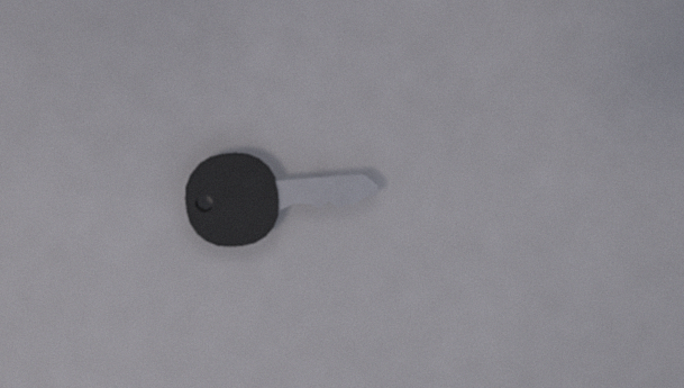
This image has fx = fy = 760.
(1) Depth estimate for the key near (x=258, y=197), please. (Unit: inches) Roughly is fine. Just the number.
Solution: 7
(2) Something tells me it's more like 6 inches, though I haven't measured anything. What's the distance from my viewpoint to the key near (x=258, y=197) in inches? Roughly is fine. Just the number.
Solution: 7
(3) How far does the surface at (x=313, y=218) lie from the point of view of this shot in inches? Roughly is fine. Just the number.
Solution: 7
